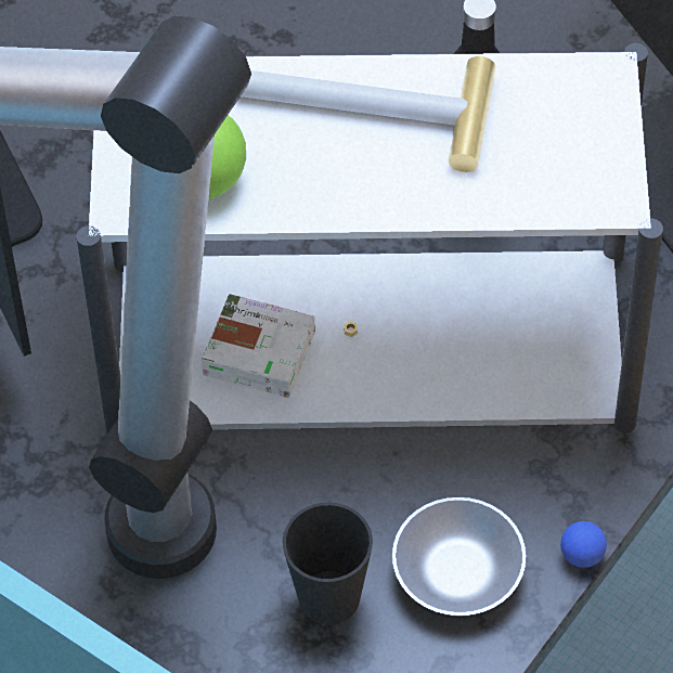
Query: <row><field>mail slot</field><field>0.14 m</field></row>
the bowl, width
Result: About 0.12 m.
